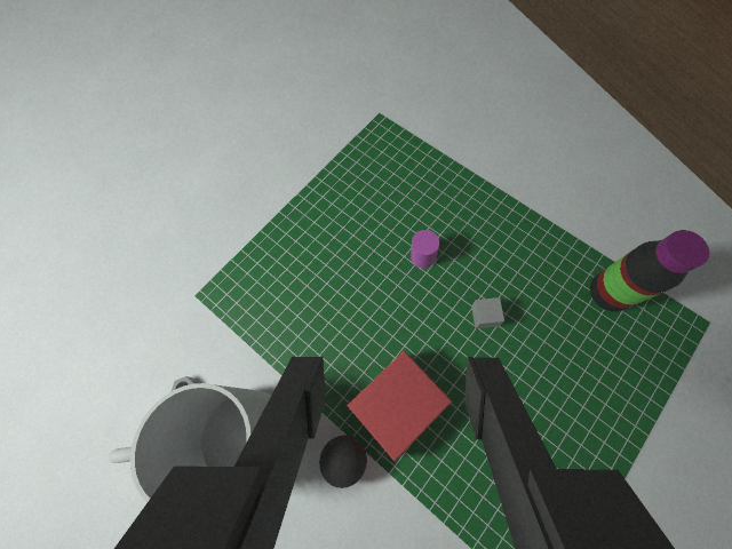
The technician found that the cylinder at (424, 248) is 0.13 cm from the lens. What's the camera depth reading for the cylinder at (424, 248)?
That 0.13 cm doesn't fit this picture. I'd estimate 35.9 cm.
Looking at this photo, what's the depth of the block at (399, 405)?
31.3 cm
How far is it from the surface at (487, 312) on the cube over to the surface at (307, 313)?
17.8 cm
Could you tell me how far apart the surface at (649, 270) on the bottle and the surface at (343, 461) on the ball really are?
28.6 cm
